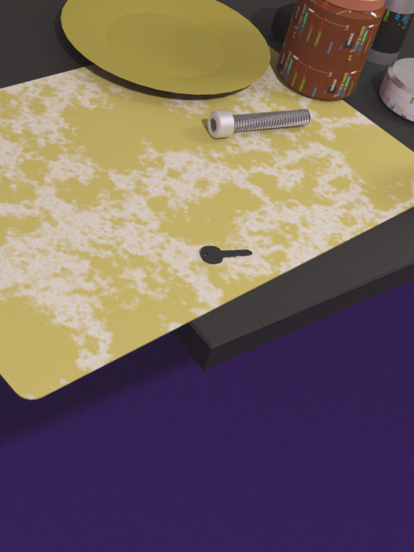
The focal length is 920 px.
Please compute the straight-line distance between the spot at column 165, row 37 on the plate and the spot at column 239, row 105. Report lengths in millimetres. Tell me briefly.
That's roughly 125 millimetres.
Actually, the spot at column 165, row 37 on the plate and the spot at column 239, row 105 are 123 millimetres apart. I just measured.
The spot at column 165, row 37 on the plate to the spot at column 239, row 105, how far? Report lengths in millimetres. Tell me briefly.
The answer is 123 millimetres.
